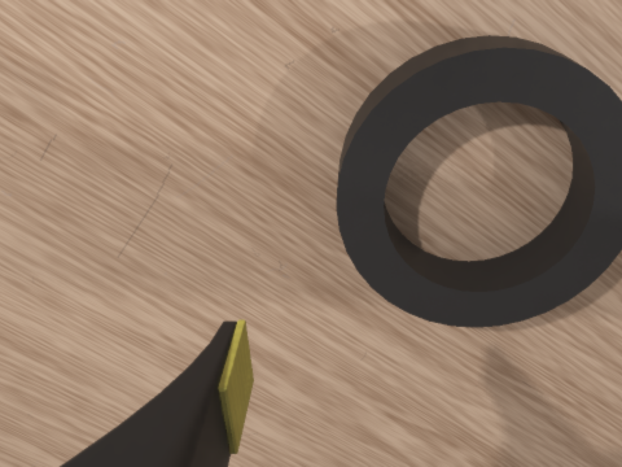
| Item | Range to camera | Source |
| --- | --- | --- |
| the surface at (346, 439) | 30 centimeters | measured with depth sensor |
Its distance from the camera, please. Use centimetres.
30 centimeters
